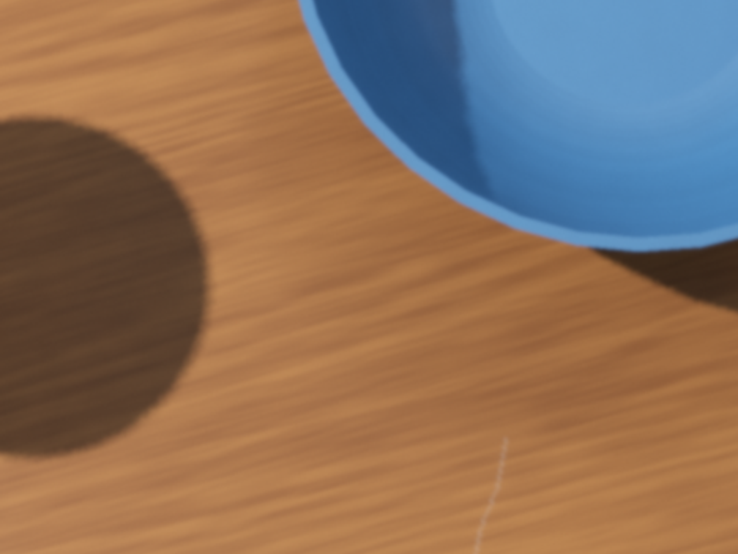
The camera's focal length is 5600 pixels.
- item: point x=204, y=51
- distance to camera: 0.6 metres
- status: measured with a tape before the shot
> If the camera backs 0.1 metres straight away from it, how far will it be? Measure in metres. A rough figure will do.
0.7 metres
